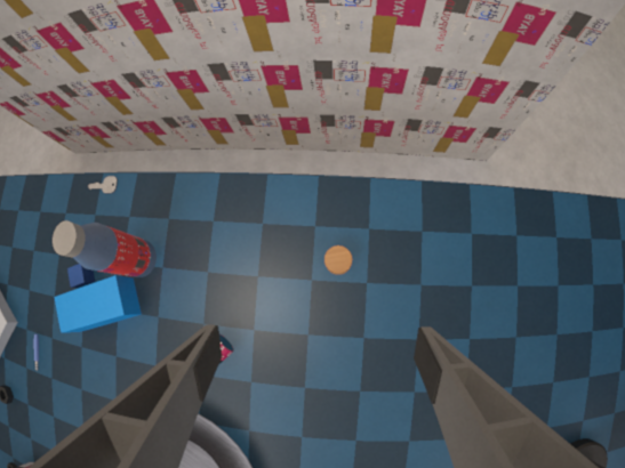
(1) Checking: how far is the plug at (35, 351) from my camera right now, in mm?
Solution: Approximately 374 millimetres.
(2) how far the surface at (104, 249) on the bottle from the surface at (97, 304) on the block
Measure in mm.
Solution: About 97 millimetres.
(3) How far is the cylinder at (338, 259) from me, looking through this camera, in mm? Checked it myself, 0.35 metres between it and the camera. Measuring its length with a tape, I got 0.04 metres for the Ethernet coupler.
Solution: 350 millimetres from the camera.
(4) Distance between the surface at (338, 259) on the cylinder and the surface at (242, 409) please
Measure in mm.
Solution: I get 192 millimetres.
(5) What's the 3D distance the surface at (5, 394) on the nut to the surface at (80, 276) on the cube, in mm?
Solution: Straight line: 259 millimetres.
